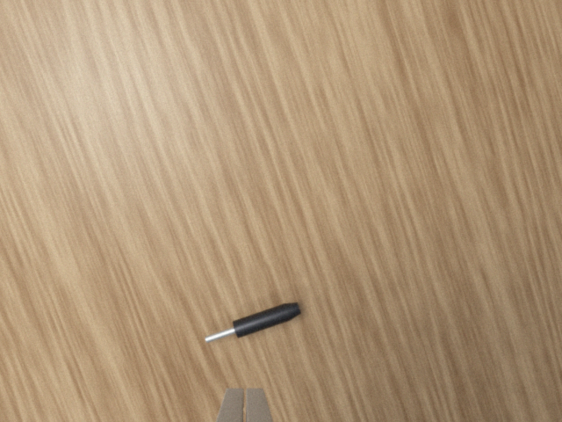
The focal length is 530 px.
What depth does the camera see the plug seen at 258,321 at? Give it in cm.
About 29.3 cm.
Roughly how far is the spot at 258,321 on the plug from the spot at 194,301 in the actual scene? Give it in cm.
About 3.9 cm.
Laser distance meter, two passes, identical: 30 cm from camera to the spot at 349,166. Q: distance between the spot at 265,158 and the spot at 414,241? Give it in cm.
About 9.7 cm.
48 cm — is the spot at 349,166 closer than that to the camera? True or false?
True.
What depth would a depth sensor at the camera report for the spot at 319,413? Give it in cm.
About 31.3 cm.
